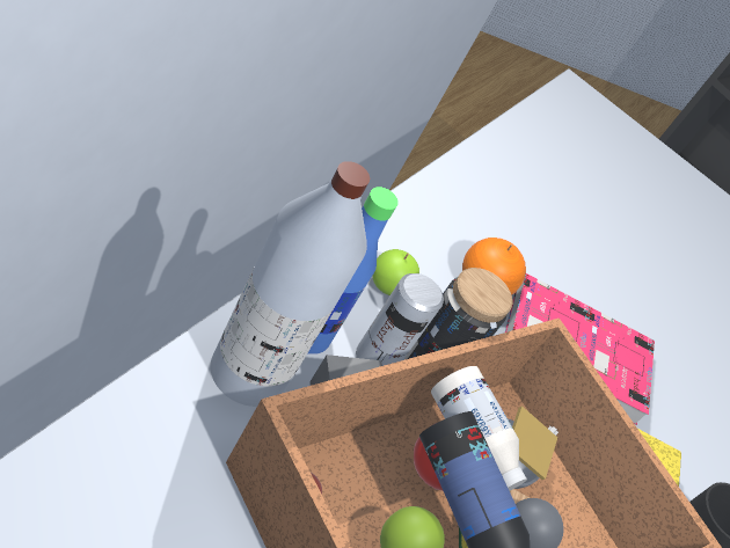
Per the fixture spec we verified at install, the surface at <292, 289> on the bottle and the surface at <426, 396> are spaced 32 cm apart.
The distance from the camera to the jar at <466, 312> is 123.5 cm.
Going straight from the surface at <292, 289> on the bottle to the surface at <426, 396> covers 32 cm.
